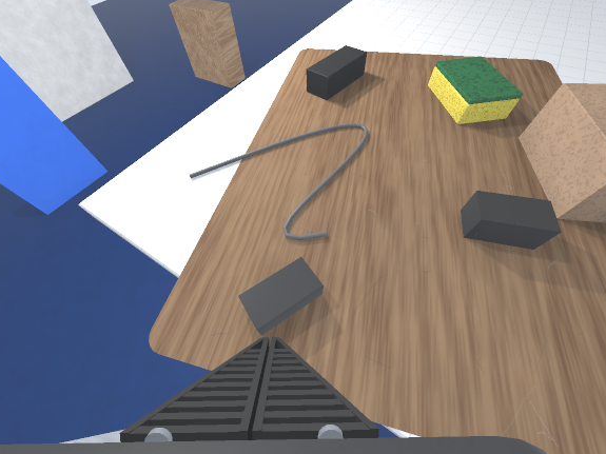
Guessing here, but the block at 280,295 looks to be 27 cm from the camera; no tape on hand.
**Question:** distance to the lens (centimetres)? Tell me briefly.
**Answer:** 20.7 cm or so.

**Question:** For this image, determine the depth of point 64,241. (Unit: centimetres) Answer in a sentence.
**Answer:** Point 64,241 sits about 120.3 cm away.

